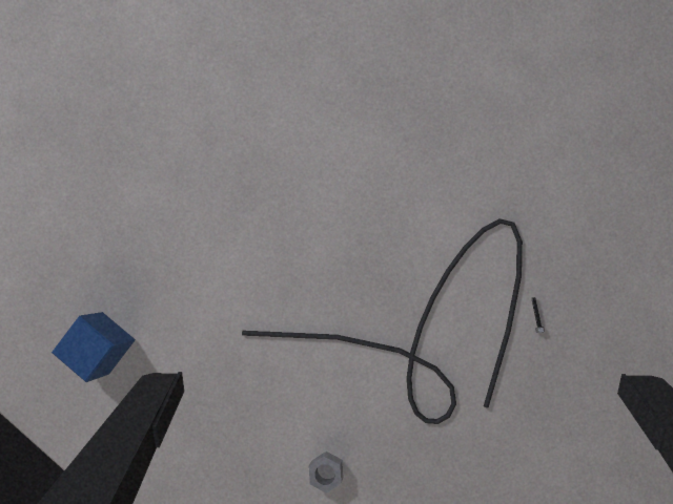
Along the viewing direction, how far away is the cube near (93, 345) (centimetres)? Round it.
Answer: 35 cm.
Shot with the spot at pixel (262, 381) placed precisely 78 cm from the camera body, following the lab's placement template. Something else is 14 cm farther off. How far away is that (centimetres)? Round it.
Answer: 92 cm.
